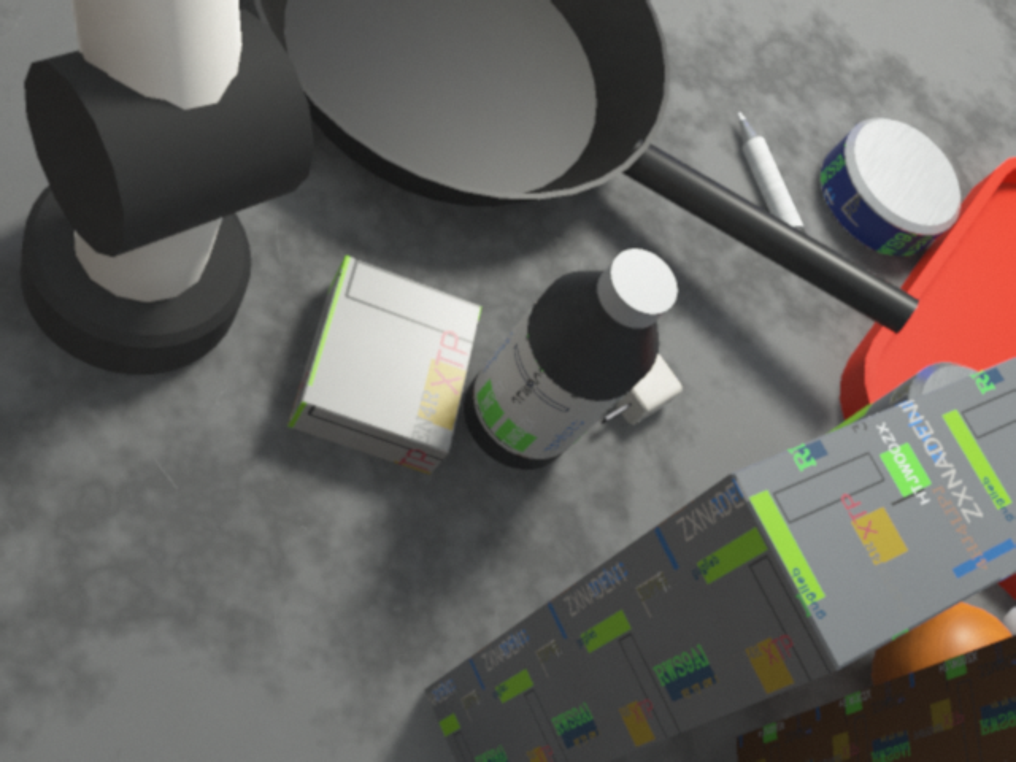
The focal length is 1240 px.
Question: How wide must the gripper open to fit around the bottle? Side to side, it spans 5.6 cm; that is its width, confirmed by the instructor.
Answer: 5.6 cm

